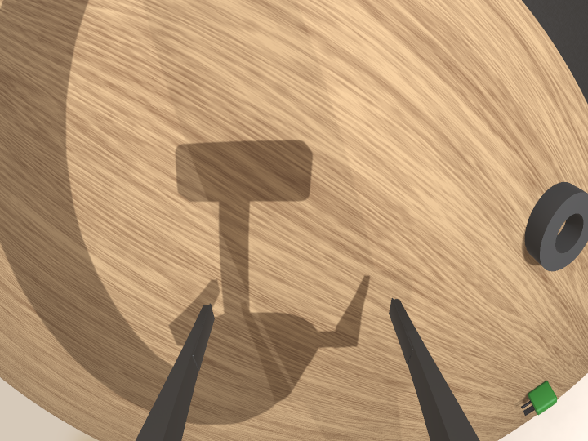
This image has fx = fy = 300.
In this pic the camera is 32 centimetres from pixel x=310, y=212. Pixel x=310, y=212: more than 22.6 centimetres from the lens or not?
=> Yes.
